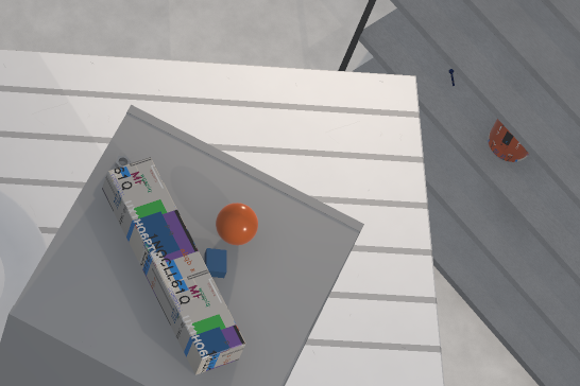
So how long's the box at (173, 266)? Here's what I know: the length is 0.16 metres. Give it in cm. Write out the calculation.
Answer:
True size ≈ 16.0 cm, as given
No estimate is needed, so the answer is 16.0 cm.
